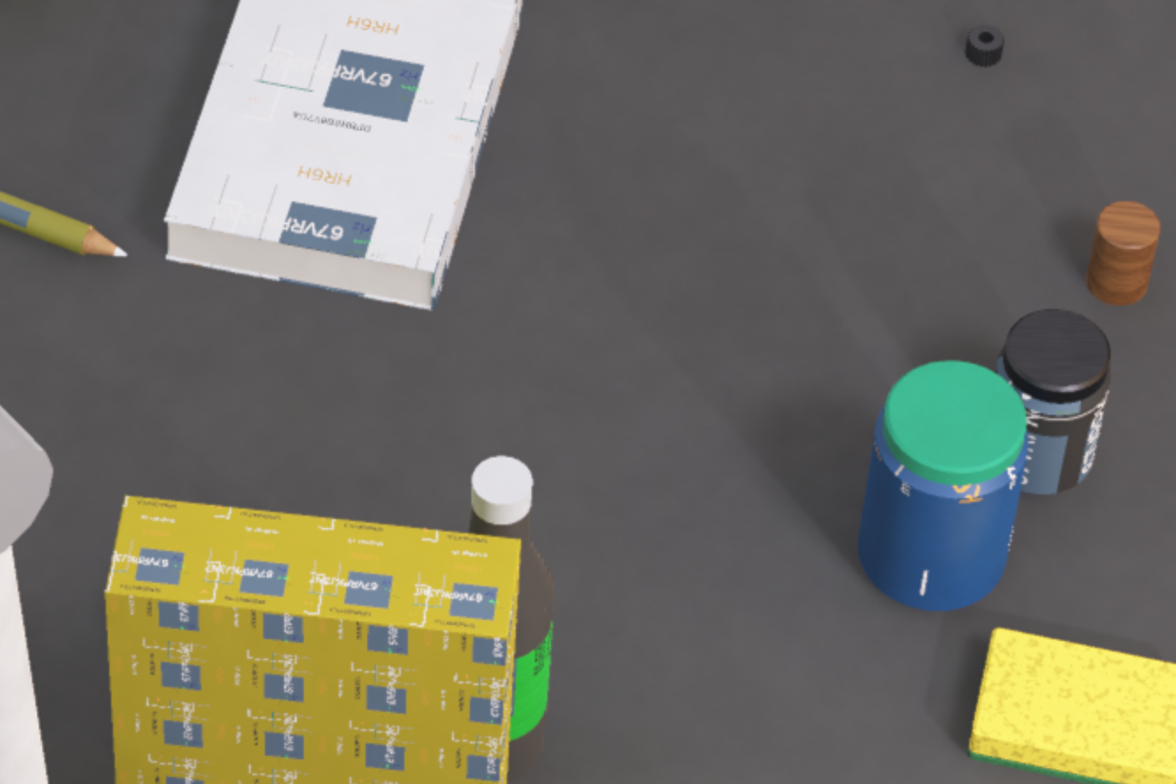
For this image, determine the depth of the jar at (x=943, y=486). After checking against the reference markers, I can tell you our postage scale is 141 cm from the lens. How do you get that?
True span ≈ 14.4 cm
Endpoints: (920, 609), (965, 362)
Span in pixels = √((965 − 920)² + (609 − 362)²) = 251 px
Focal length ≈ 4790 px
Depth = focal length × true span ÷ span in pixels = 4790 × 14.4 ÷ 251 = 274.8 cm
